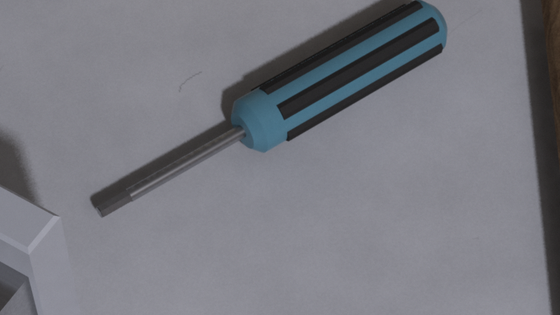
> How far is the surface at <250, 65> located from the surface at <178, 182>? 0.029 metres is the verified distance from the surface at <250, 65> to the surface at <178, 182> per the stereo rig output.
0.029 metres
